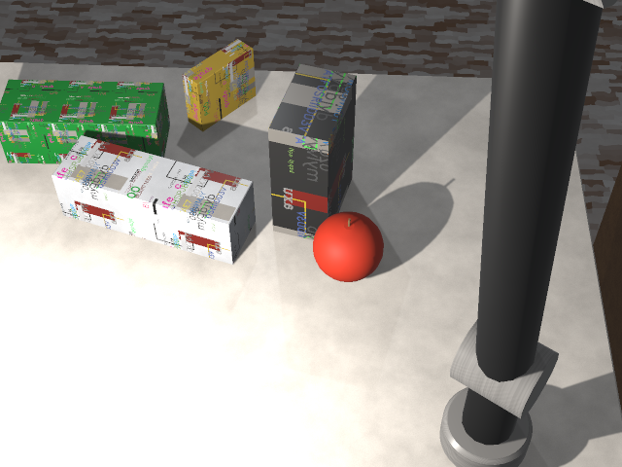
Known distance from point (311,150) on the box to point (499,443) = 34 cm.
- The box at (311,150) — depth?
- Around 99 cm.
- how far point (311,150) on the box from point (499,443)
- 34 cm.
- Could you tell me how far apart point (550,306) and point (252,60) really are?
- Around 47.1 cm.
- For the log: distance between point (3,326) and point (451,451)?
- Around 48.3 cm.
